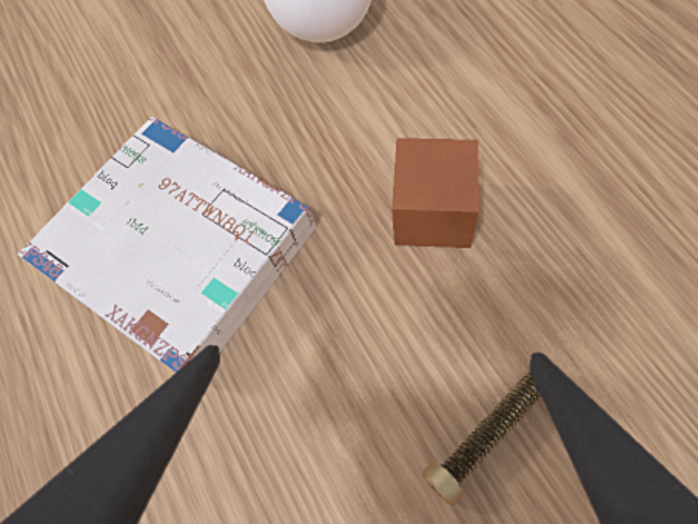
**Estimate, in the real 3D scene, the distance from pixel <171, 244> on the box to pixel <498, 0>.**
255 mm

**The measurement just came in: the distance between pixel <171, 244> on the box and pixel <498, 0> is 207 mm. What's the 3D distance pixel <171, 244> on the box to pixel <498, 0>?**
207 mm

